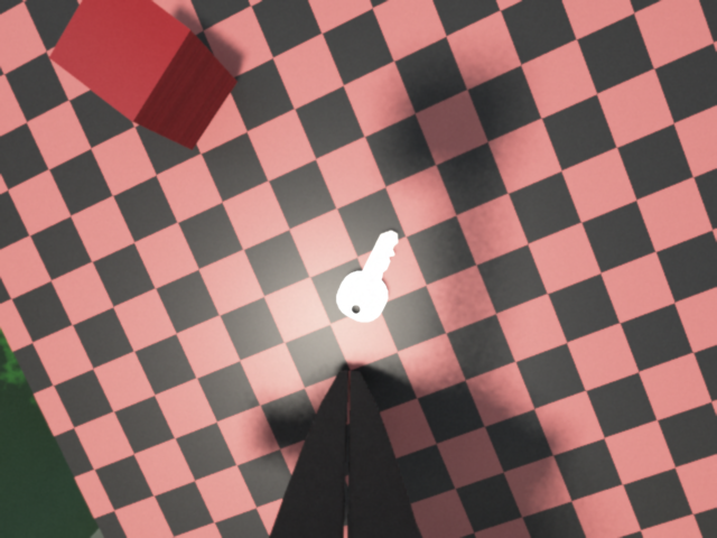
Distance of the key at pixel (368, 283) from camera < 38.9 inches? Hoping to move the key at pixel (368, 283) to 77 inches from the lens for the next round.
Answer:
Yes
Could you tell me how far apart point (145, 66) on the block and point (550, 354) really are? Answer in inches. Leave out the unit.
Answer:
6.7
